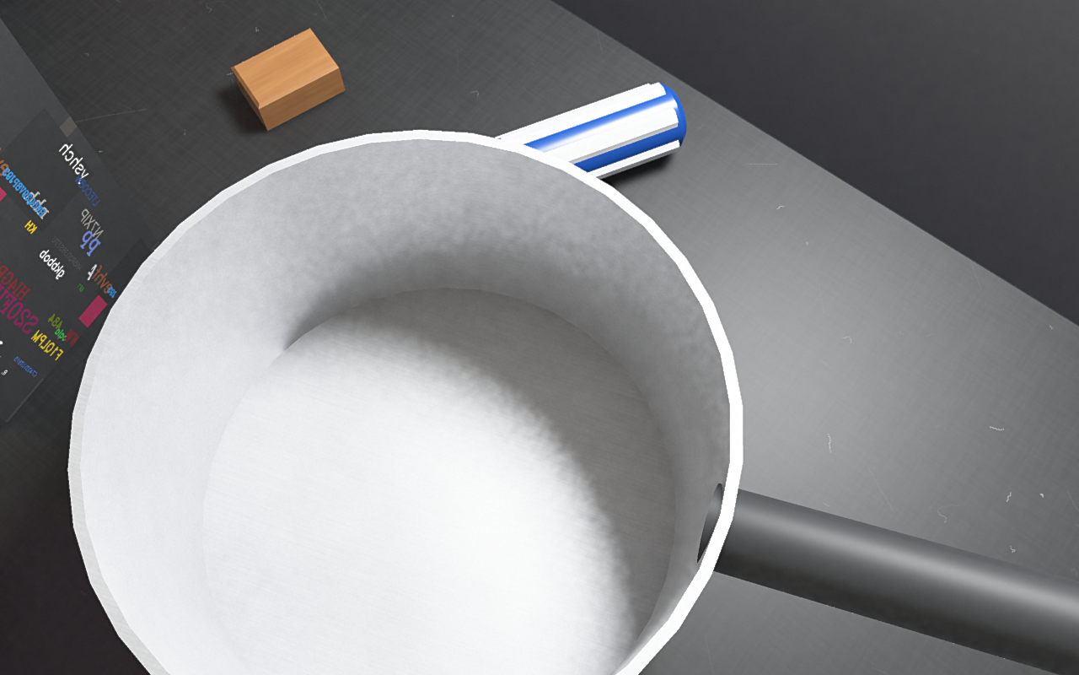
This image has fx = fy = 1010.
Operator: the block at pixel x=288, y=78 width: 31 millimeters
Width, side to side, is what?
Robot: 31 millimeters
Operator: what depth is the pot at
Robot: 296 millimeters
